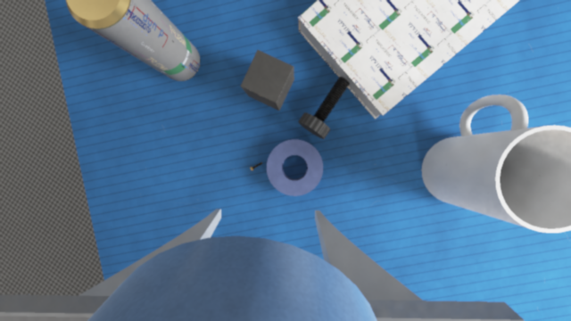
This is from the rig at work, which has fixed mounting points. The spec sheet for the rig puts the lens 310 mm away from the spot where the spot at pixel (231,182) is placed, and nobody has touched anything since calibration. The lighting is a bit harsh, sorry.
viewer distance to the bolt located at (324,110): 276 mm
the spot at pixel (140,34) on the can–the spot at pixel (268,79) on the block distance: 125 mm
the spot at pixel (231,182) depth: 310 mm
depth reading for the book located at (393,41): 268 mm
